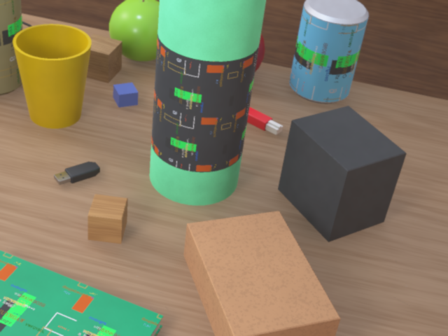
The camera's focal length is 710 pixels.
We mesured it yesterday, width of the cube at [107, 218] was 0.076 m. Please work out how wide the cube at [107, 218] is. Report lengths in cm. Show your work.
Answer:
Real size = 7.6 cm (from the question)
Answer: 7.6 cm
